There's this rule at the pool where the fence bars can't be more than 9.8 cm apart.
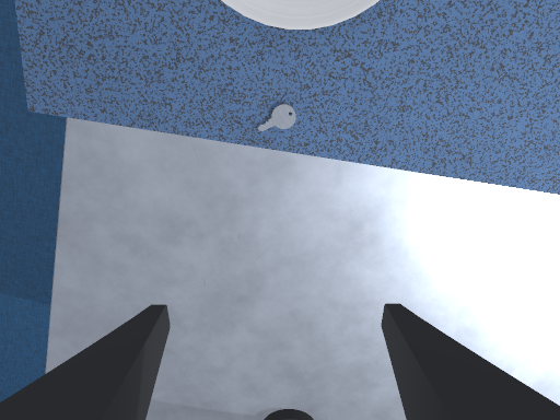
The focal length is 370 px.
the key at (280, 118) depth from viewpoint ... 39.3 cm
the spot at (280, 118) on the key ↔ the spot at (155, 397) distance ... 47.4 cm
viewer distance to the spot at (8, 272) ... 140.6 cm
